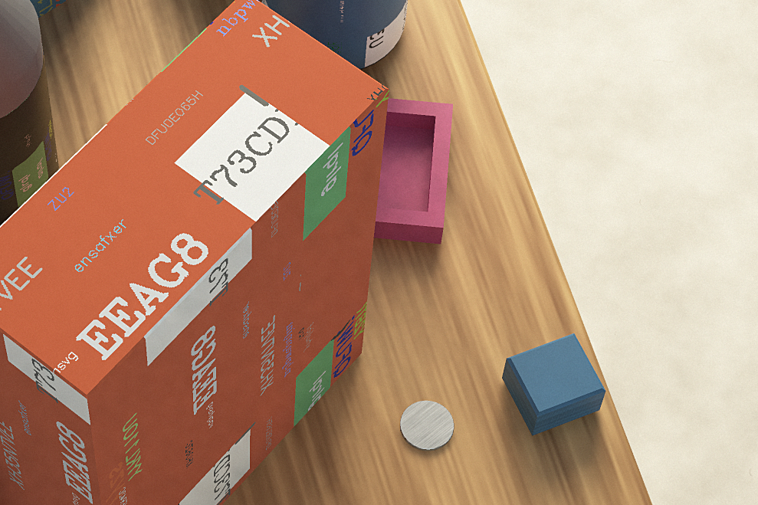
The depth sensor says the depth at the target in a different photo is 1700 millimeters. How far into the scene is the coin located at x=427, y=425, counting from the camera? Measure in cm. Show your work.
Physical size ~ 2.2 cm
Edge pixels: (400, 426), (454, 426)
Size in the image = 454 - 400 = 54 px
Focal length ~ 2210 px
Distance from the camera = focal length * physical size / size in the image = 2210 * 2.2 / 54 = 90.0 cm
